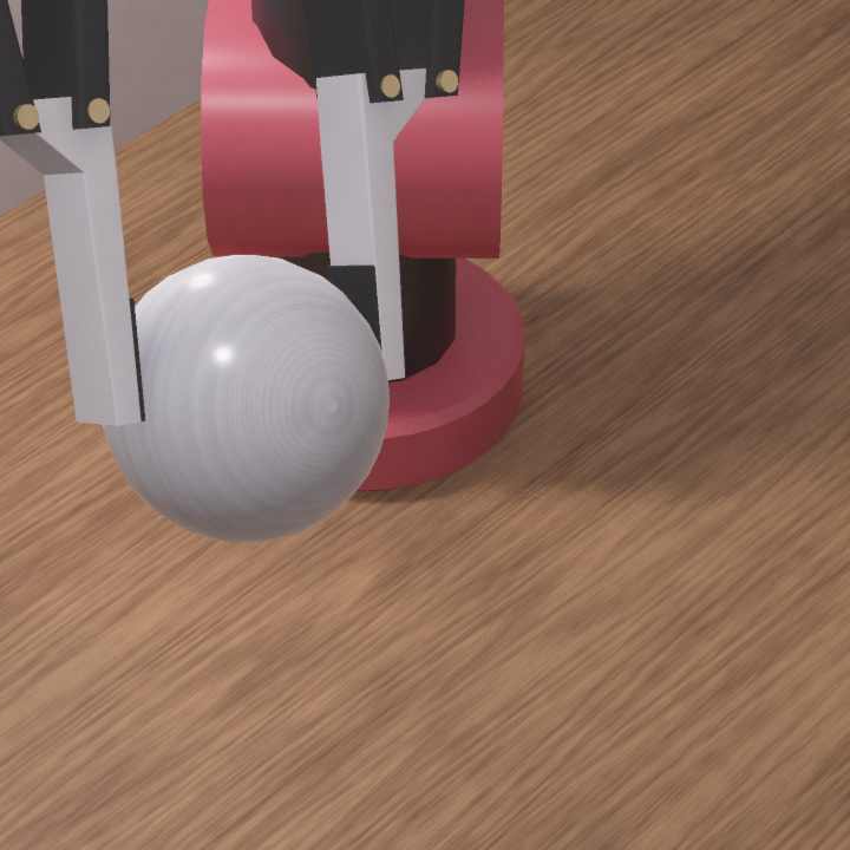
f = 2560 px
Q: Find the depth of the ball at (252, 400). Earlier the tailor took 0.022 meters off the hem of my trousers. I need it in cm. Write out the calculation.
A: Physical span ≈ 4.9 cm
Edges: (141, 370), (382, 436)
Span in pixels = √((382 − 141)² + (436 − 370)²) = 250 px
Distance from the camera = focal length × physical span / span in pixels = 2560 × 4.9 / 250 = 50.2 cm
